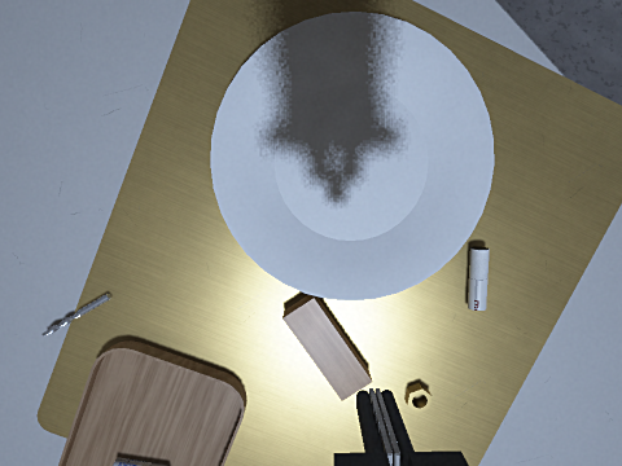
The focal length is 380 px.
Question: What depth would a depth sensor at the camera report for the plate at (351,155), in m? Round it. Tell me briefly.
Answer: Estimated at 0.29 metres.

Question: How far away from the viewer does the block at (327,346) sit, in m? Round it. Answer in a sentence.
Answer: The depth is 0.3 metres.

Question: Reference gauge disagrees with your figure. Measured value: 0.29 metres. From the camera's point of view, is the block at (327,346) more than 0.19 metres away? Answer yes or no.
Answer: Yes.

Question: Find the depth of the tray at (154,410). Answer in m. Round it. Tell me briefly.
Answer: 0.31 metres.

